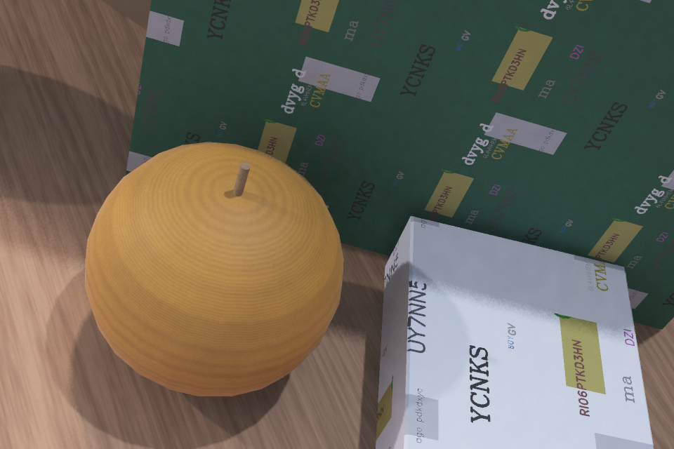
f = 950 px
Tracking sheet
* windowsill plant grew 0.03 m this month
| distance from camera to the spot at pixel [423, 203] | 0.3 m |
